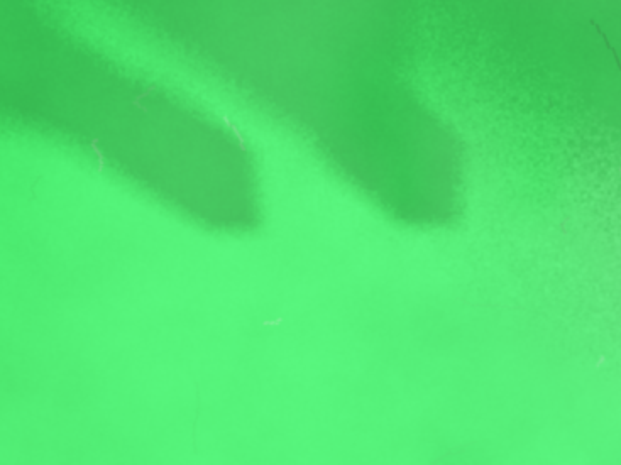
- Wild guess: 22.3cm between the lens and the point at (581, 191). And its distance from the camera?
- Approximately 19.3cm.
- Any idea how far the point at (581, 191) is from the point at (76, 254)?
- Approximately 10.4cm.
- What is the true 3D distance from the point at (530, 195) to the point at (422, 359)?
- Approximately 4.5cm.
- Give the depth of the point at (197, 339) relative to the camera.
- Approximately 21.5cm.
